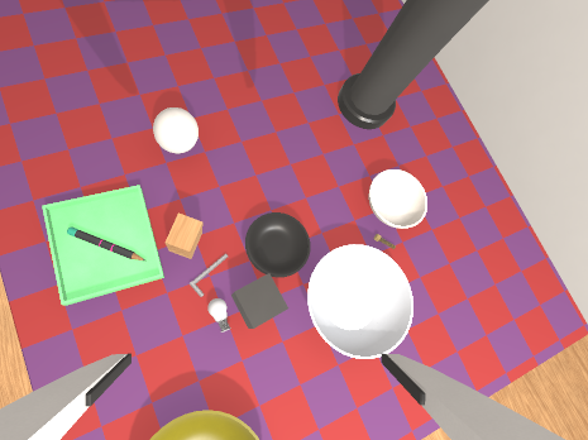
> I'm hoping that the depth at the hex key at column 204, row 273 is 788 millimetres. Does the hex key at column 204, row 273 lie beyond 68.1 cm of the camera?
no
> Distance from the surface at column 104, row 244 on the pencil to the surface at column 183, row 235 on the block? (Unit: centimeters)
9.9 cm
